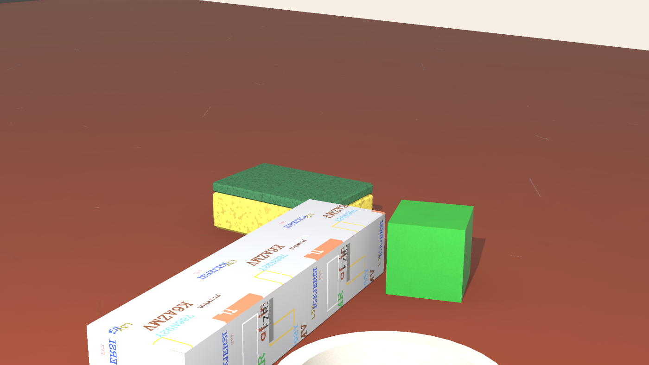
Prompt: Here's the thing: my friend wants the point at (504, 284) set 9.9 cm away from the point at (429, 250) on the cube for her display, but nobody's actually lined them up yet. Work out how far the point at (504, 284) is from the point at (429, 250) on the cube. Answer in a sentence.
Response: Between the point at (429, 250) on the cube and the point at (504, 284), the distance is 5.5 cm.

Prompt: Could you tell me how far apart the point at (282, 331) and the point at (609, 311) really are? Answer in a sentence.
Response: A straight line from the point at (282, 331) to the point at (609, 311) would be 17.3 cm long.

